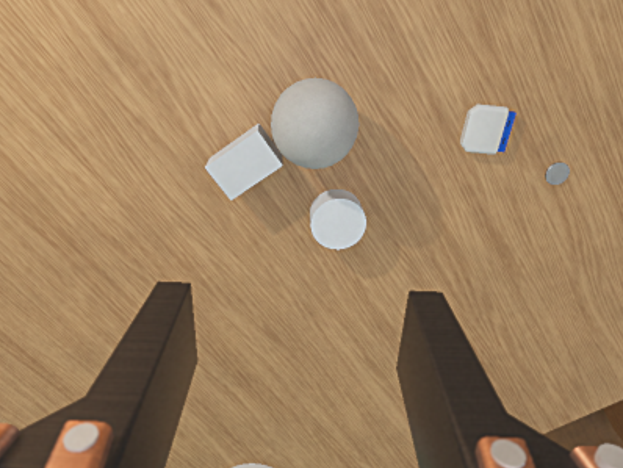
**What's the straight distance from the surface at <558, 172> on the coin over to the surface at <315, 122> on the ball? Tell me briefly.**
About 234 millimeters, straight-line.

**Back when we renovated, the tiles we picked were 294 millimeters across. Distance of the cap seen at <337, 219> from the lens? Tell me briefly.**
414 millimeters.

